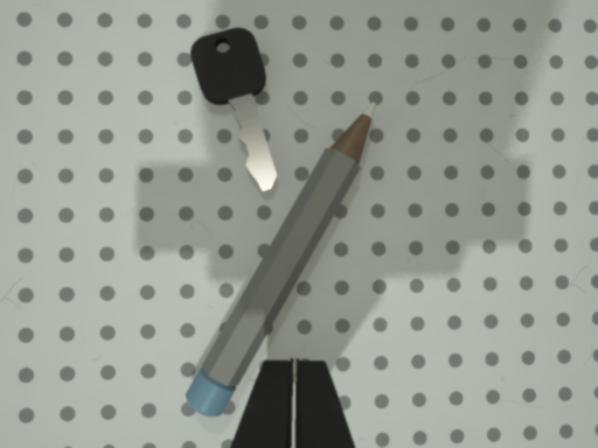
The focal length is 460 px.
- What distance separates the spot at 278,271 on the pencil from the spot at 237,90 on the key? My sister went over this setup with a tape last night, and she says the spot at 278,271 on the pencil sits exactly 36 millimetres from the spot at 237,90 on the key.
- Going straight from the spot at 278,271 on the pencil to the spot at 237,90 on the key covers 36 millimetres.
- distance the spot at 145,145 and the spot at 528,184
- From the spot at 145,145 to the spot at 528,184 it is 79 millimetres.
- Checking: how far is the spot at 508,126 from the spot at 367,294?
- The Euclidean distance from the spot at 508,126 to the spot at 367,294 measures 46 millimetres.
